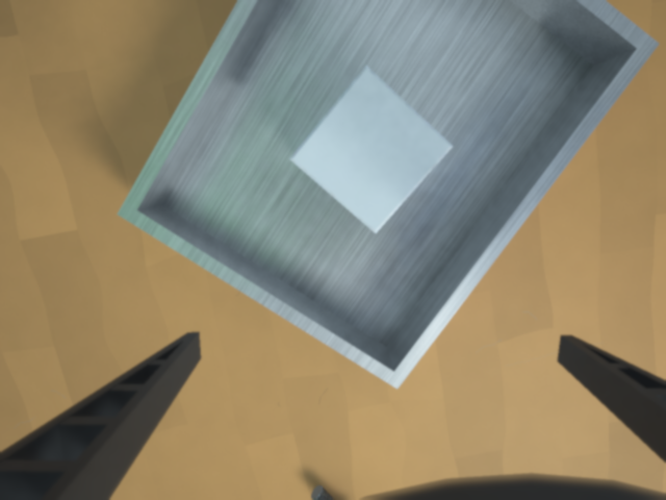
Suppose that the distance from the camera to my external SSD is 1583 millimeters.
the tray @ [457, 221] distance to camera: 190 millimeters
